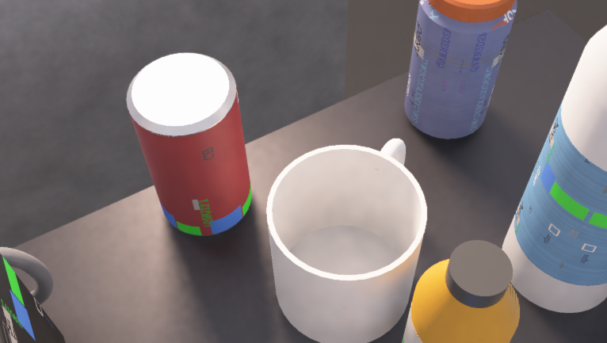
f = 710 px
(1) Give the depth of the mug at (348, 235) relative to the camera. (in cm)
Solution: 50
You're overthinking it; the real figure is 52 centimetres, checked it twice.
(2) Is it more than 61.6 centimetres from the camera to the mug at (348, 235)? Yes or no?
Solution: No.
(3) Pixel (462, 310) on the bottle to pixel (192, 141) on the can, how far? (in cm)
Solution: 18.7
